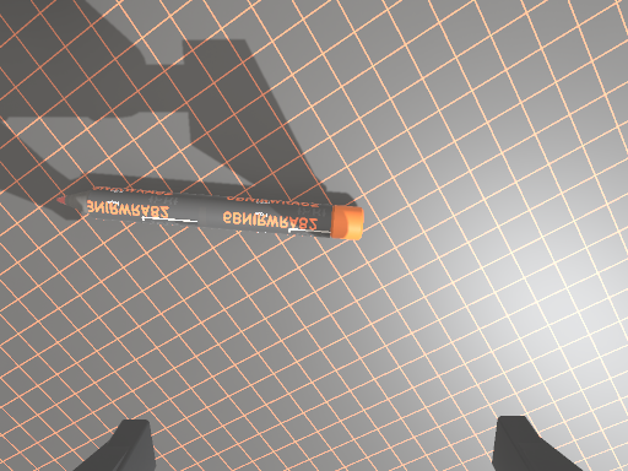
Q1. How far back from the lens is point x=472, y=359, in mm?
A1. Approx. 197 millimeters.

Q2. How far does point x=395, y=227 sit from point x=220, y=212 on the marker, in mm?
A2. Approx. 75 millimeters.

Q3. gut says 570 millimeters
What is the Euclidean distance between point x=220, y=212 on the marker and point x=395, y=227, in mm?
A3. Approx. 75 millimeters.

